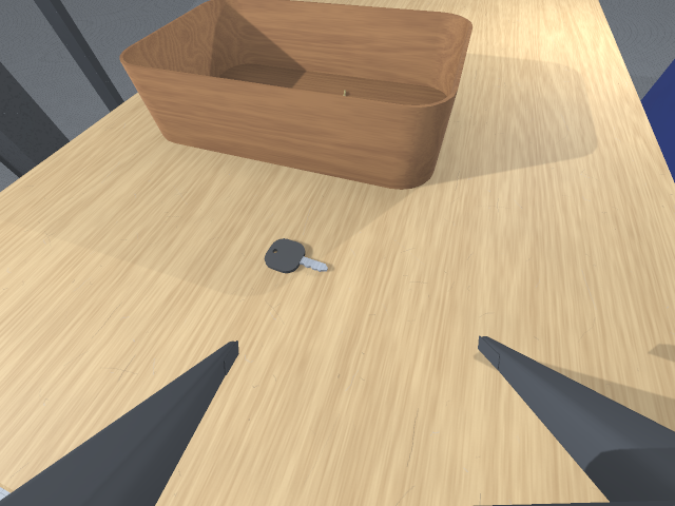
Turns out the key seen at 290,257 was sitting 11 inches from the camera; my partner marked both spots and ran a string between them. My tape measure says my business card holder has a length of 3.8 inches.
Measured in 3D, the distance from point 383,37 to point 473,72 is 6.5 inches.
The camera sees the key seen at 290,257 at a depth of 11 inches.
